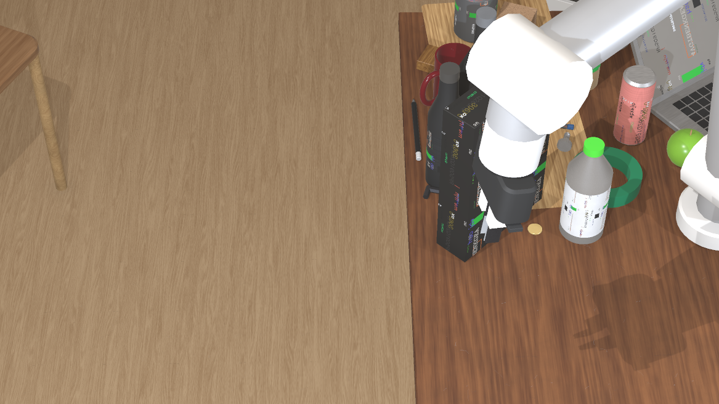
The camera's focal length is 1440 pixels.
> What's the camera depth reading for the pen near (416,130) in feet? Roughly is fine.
8
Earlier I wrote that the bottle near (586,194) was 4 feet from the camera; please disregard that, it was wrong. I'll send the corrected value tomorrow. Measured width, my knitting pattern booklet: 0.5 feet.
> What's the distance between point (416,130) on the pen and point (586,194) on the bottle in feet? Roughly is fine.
1
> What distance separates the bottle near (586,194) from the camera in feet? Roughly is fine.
7
